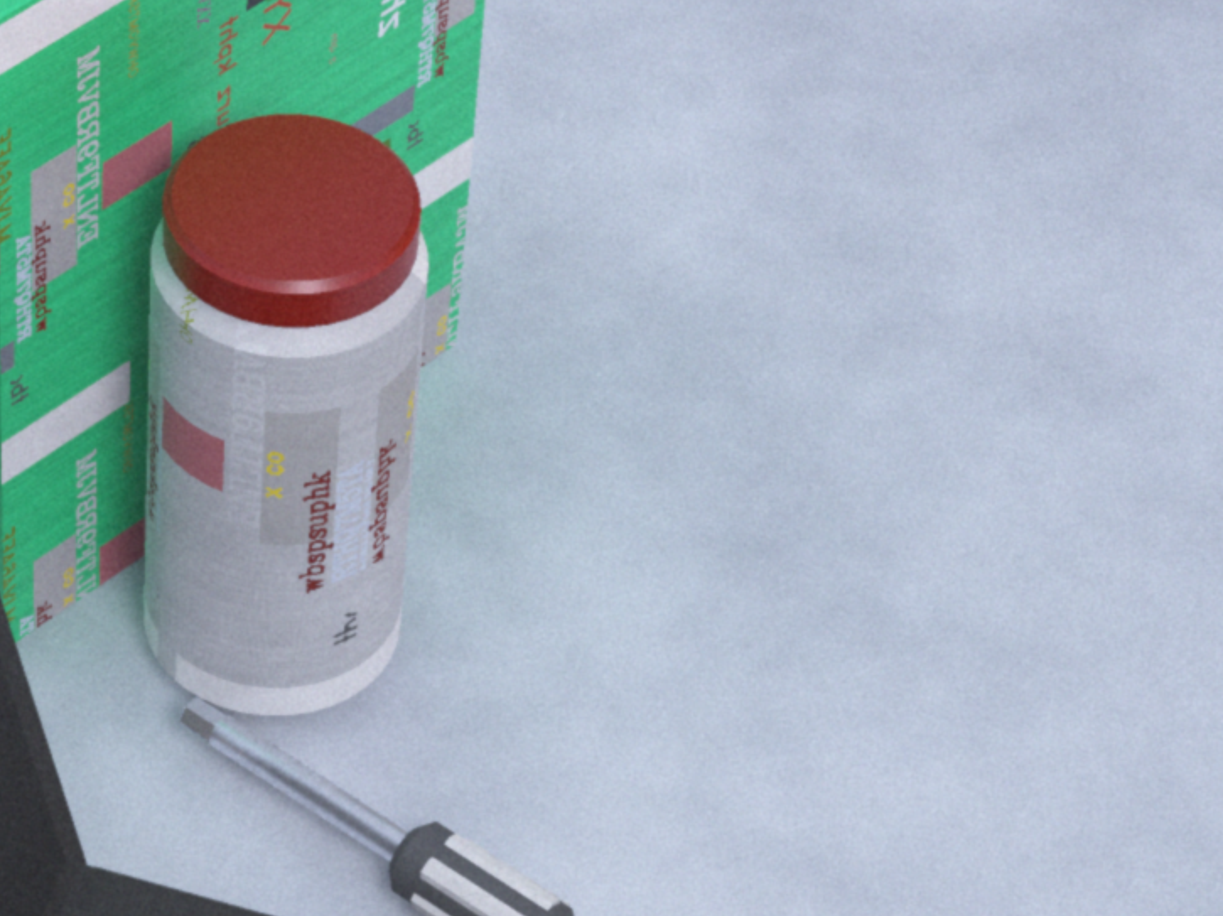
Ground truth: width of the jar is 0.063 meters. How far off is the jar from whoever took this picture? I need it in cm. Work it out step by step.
Actual size ≈ 6.3 cm (as stated)
Opposite edges: (149, 411), (416, 416)
Size in the image = √((416 - 149)² + (416 - 411)²) = 267 px
Focal length ≈ 4880 px
Depth = focal length · actual size / size in the image = 4880 · 6.3 / 267 = 115.1 cm
